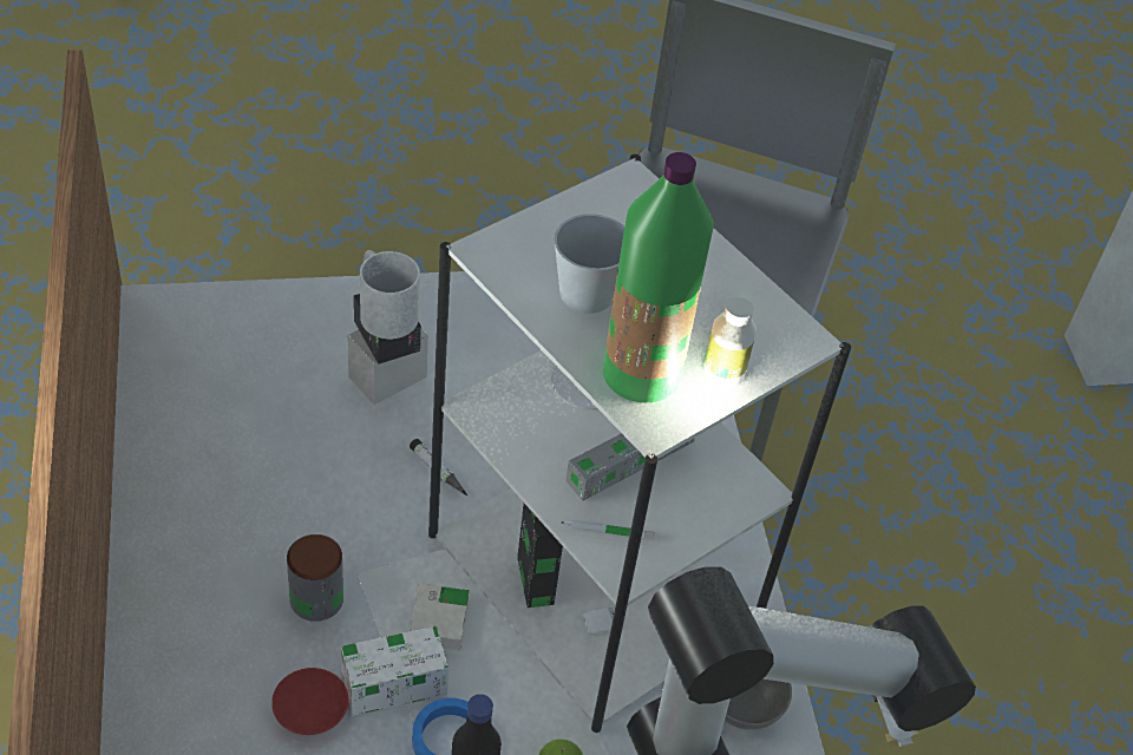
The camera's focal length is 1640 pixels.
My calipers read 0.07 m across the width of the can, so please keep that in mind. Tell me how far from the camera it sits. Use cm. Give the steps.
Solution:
True span = 7.0 cm (your figure)
Edges: (288, 578), (342, 578)
Apparent span = 342 - 288 = 54 px
Distance from the camera = focal length * true span / apparent span = 1640 * 7.0 / 54 = 212.6 cm
